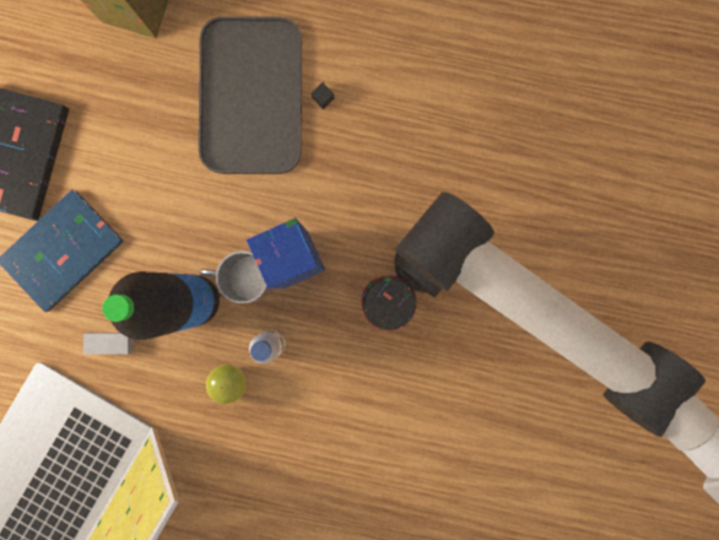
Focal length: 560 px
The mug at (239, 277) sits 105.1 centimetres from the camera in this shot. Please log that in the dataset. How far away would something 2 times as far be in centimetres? 210.2 centimetres.
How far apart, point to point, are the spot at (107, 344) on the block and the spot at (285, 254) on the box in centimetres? 43.1 centimetres.
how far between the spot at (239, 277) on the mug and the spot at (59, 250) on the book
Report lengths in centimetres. 33.3 centimetres.
